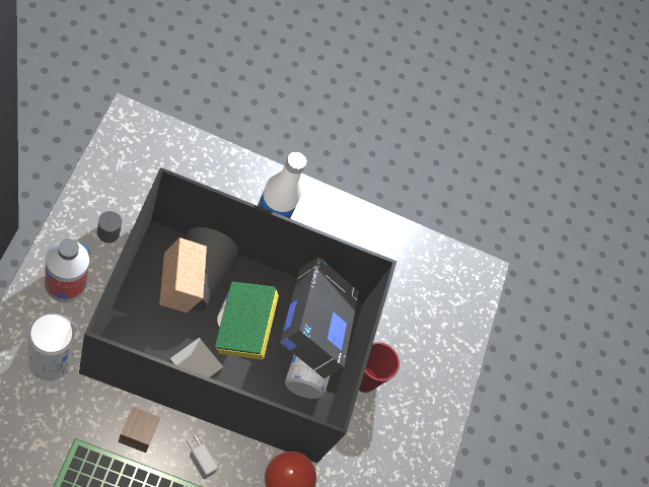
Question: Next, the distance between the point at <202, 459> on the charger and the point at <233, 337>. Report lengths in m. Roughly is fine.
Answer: 0.2 m

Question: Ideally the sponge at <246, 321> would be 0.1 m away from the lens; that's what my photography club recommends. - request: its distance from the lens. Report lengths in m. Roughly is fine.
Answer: 1.6 m

